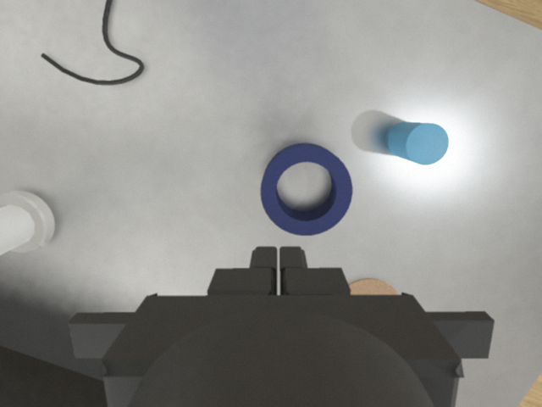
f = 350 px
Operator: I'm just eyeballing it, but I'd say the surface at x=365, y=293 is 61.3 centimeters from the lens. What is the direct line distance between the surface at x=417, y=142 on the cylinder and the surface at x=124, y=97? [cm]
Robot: 37.5 cm
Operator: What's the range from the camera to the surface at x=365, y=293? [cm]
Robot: 51.4 cm
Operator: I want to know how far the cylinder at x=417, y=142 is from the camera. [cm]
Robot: 38.3 cm
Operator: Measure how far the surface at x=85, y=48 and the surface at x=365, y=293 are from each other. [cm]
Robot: 51.1 cm
